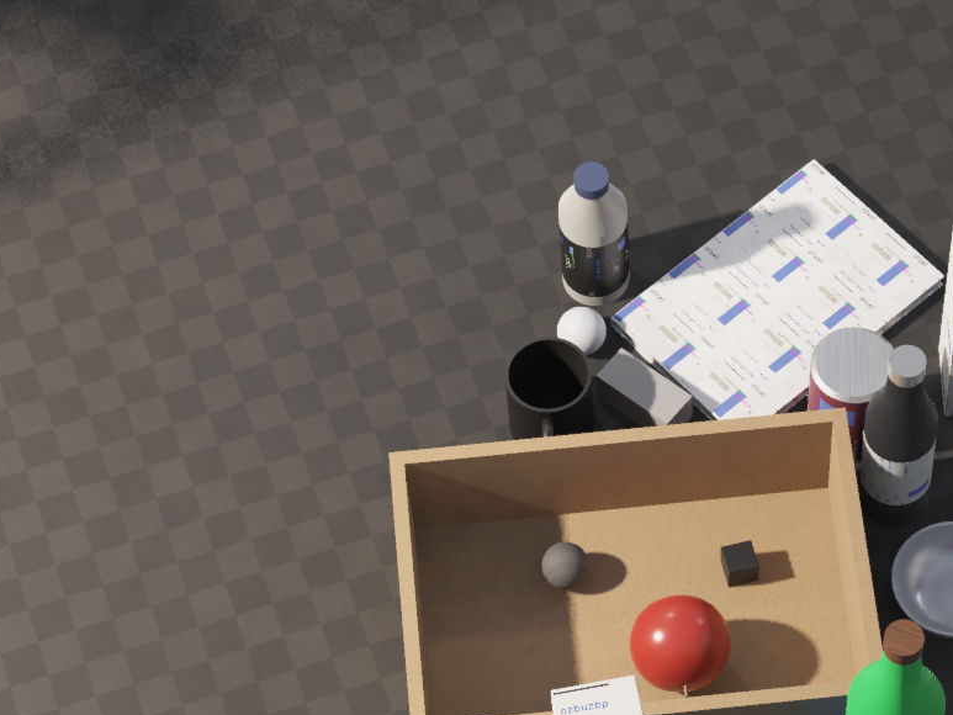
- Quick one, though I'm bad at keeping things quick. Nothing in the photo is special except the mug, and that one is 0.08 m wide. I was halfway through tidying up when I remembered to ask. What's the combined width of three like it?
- 0.24 m
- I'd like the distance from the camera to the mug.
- 3.36 m
